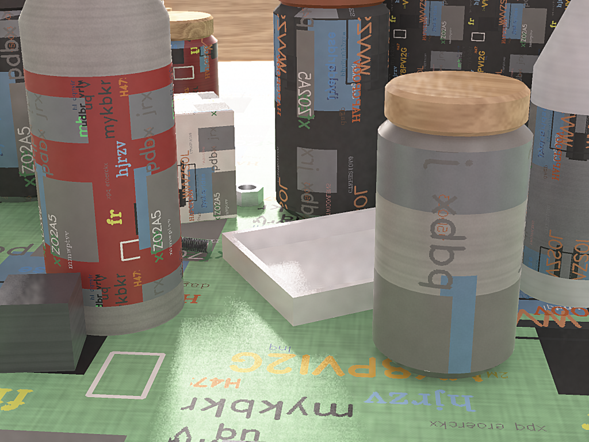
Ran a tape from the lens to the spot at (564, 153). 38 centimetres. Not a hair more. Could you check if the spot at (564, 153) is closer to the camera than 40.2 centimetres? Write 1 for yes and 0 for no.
1
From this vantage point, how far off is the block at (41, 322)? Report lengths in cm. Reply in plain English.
That's 34.2 centimetres.
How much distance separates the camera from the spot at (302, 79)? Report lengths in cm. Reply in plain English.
The depth is 47.6 centimetres.
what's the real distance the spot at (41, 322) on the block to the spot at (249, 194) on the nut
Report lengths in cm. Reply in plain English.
Straight line: 20.5 centimetres.
